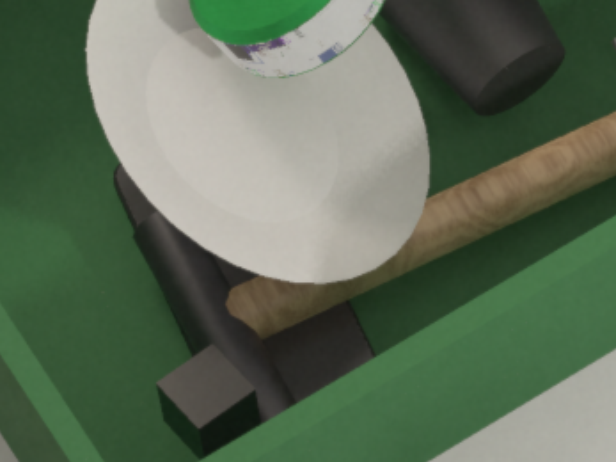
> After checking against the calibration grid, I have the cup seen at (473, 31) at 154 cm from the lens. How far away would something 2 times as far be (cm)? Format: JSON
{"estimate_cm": 308}
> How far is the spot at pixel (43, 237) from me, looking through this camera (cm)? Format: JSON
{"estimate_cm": 156}
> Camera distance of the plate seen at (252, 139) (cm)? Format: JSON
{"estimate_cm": 152}
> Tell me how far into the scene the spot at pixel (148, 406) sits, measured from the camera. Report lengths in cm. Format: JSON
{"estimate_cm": 153}
